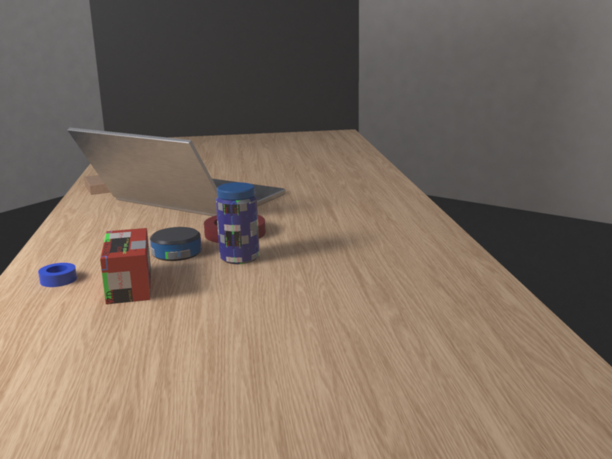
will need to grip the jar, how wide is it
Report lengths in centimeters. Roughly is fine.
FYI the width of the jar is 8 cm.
8 cm
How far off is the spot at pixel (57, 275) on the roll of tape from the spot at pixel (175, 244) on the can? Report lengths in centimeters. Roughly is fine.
23 cm
